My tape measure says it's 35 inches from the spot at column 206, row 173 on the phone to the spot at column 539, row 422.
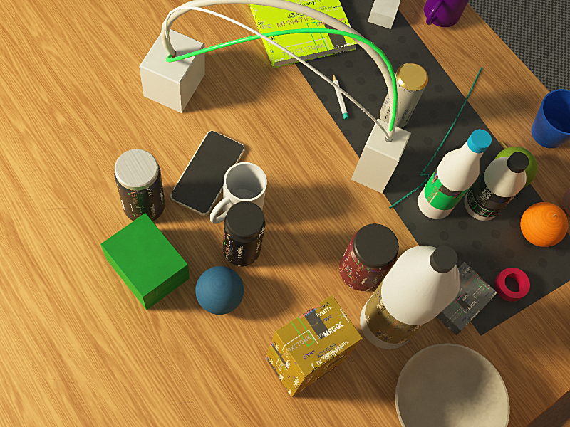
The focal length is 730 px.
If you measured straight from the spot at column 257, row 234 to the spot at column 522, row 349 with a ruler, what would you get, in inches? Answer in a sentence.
The distance from the spot at column 257, row 234 to the spot at column 522, row 349 is 23 inches.
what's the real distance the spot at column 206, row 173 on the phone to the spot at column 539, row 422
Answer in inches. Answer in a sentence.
A string stretched from the spot at column 206, row 173 on the phone to the spot at column 539, row 422 would measure 35 inches.
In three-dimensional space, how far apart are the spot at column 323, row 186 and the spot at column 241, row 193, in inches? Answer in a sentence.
From the spot at column 323, row 186 to the spot at column 241, row 193 it is 7 inches.
